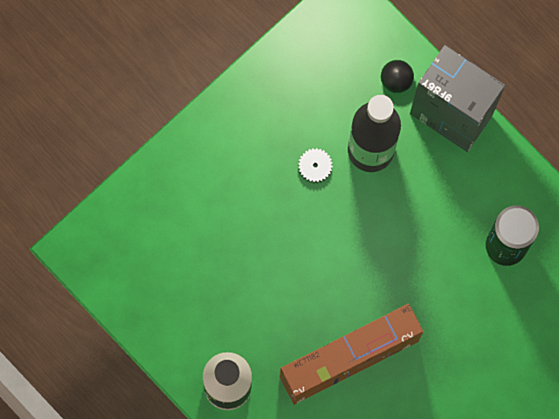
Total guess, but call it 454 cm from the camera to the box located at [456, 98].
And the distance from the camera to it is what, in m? Approximately 3.02 metres
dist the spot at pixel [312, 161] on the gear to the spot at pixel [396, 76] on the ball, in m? Approximately 0.15 metres
